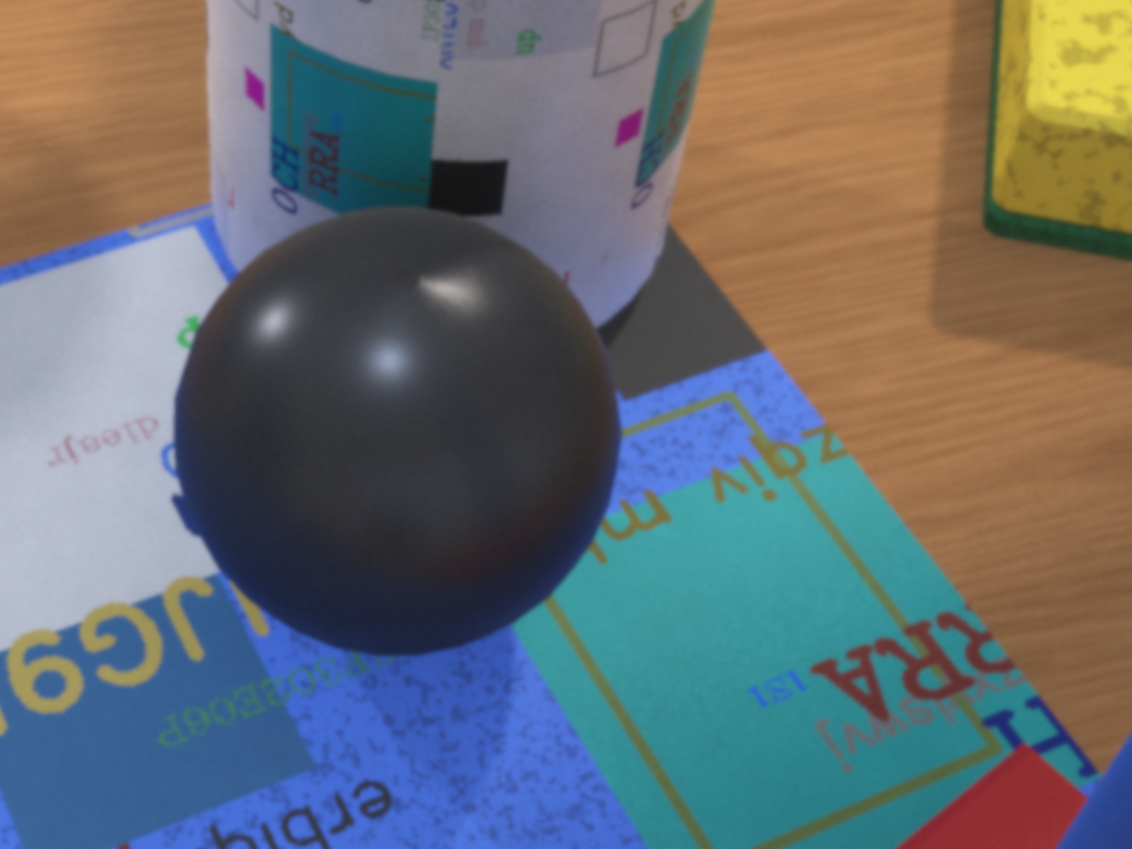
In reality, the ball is 64 millimetres wide.
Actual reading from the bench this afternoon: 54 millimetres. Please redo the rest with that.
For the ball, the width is 54 millimetres.
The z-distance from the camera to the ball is 229 millimetres.
